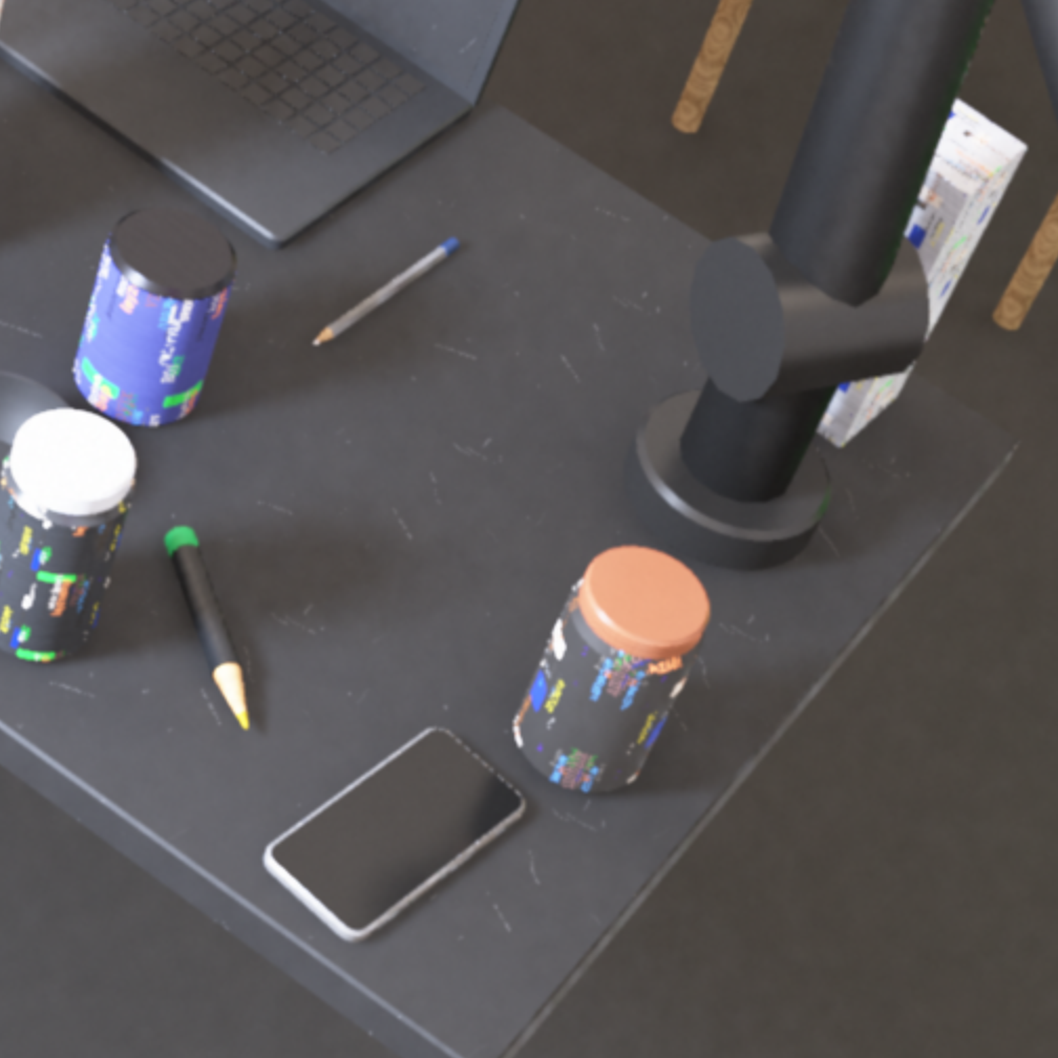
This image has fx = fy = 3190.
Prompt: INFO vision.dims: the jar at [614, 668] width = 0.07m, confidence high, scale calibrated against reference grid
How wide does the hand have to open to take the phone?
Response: 0.07m.

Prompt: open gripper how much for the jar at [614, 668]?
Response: 0.07m.

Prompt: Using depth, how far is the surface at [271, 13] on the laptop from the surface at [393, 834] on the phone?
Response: 0.64m.

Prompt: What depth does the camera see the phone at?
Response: 1.6m.

